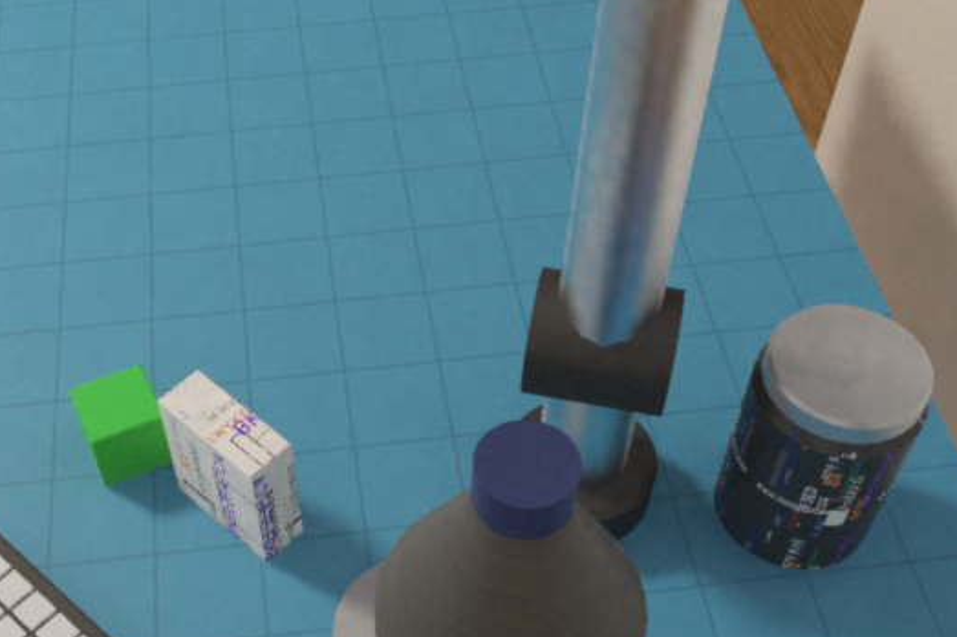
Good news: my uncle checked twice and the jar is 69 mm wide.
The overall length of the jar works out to 118 mm.
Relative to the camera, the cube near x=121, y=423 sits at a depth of 592 mm.
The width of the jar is 69 mm.
